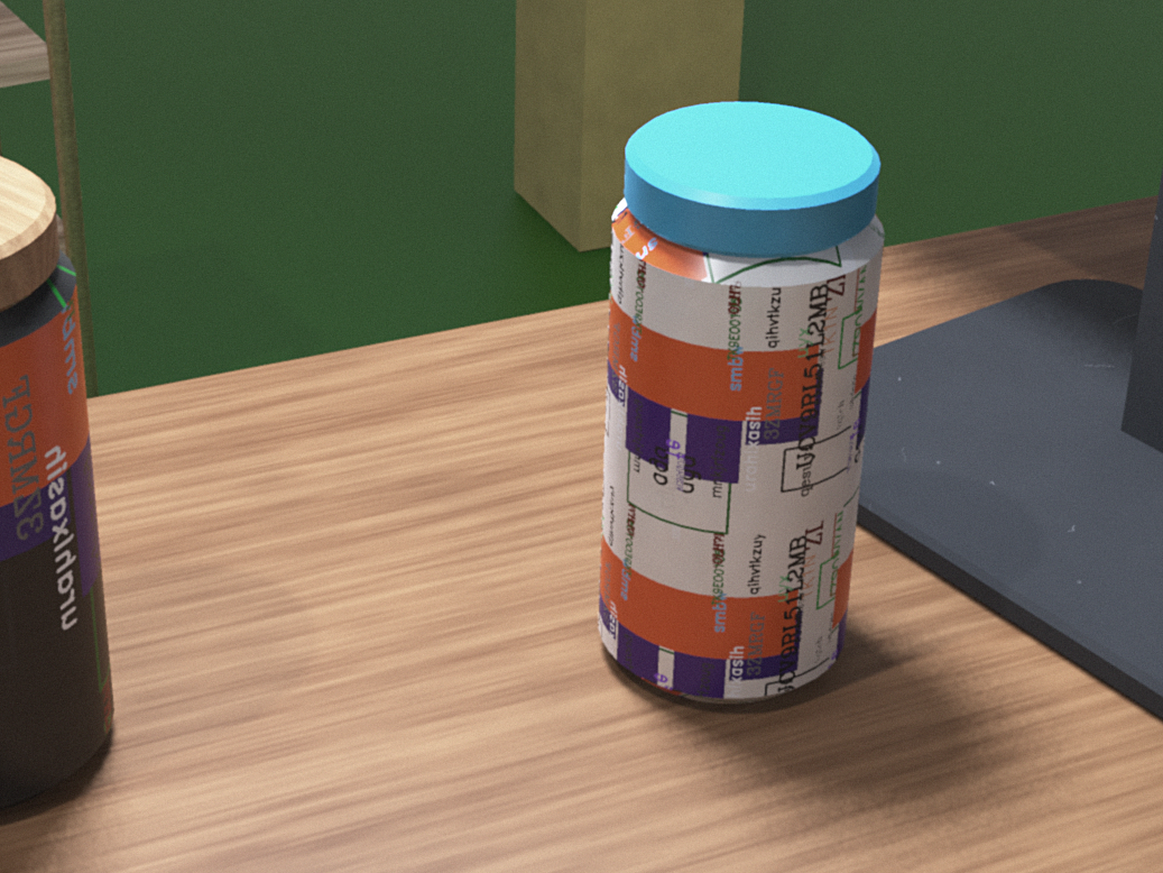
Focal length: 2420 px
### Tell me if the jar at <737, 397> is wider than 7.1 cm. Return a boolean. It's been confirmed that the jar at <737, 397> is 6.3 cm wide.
false

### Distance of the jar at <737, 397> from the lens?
56.6 cm

